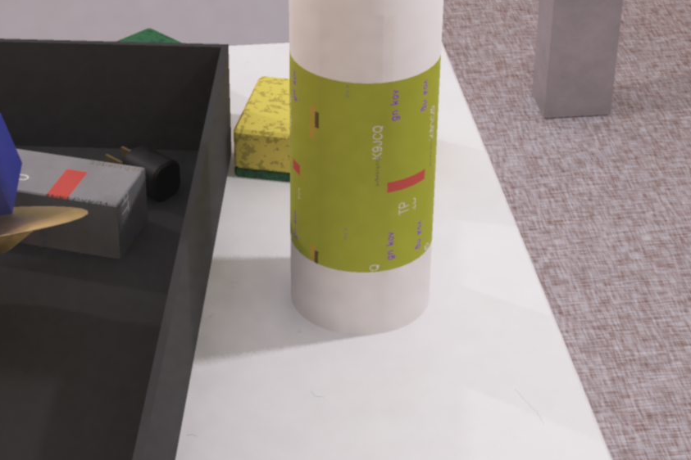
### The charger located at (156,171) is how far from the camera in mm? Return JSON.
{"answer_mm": 1002}

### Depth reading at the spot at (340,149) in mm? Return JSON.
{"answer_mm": 852}

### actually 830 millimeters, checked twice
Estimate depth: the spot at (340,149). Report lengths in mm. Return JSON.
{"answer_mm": 830}

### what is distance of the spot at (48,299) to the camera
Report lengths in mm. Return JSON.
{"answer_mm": 905}

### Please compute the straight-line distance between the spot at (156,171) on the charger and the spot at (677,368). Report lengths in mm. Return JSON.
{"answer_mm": 1161}

